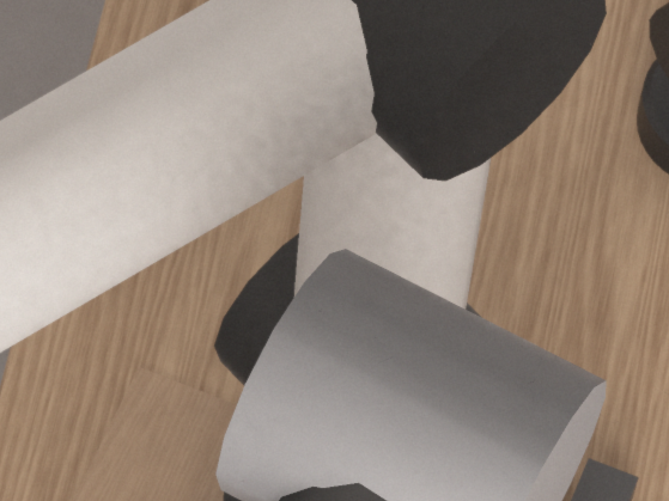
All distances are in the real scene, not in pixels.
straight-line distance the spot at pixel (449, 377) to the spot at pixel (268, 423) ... 7cm
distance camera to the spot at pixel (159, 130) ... 149cm
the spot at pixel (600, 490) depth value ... 199cm
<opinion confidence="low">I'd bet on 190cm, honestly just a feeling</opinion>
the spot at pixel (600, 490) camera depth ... 199cm
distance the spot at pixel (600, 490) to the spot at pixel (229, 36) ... 56cm
